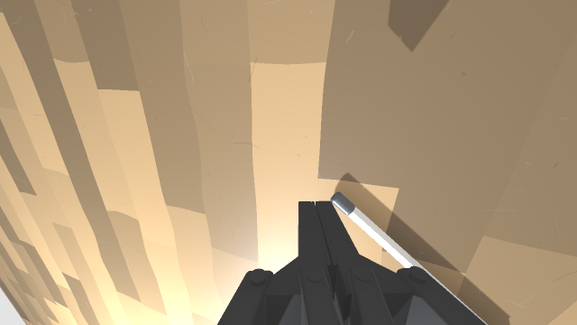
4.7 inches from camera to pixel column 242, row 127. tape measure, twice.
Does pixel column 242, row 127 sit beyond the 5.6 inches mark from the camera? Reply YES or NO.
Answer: NO
